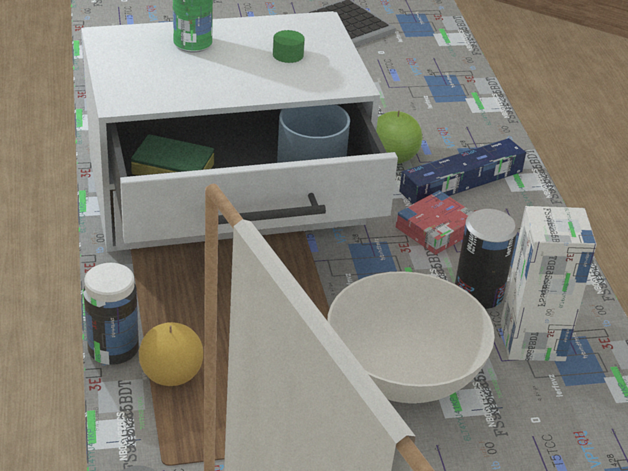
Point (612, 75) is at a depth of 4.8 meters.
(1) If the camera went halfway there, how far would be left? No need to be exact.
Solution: That comes to 2.4 meters.
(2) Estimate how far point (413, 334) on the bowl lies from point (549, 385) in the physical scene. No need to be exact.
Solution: It comes to 0.2 meters.
